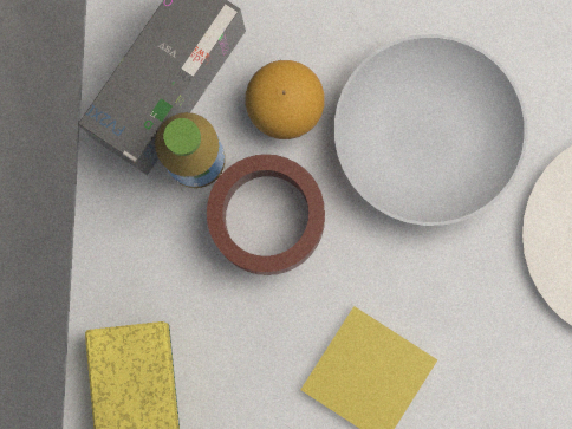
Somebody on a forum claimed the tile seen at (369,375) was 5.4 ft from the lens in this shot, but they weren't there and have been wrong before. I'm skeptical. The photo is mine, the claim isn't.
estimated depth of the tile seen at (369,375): 4.8 ft
